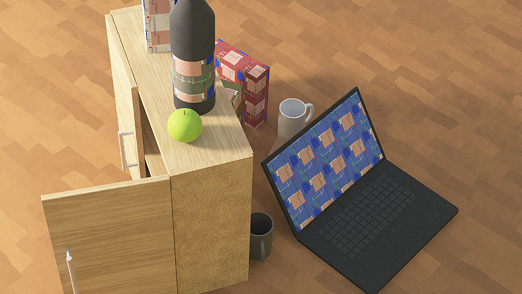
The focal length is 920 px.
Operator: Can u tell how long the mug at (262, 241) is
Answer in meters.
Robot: 0.12m
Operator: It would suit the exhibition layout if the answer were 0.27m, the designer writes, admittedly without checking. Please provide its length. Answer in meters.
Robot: 0.12m
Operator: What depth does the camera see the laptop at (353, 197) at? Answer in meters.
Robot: 2.34m
